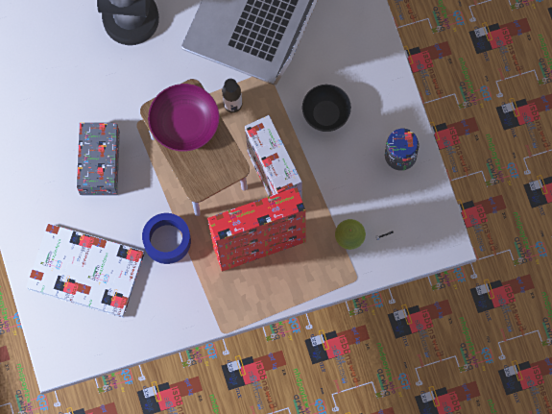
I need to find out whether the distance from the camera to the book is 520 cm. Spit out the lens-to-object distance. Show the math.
Real size ≈ 23.1 cm
Edges: (37, 256), (134, 284)
Apparent size = √((134 - 37)² + (284 - 256)²) = 101 px
Focal length ≈ 1870 px
Depth = focal length × real size / apparent size = 1870 × 23.1 / 101 = 427.7 cm
